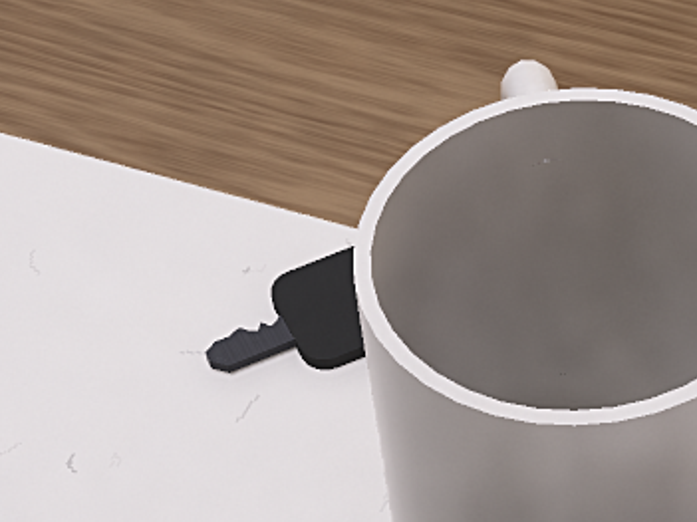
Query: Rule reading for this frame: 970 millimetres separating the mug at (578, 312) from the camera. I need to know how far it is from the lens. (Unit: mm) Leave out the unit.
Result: 970
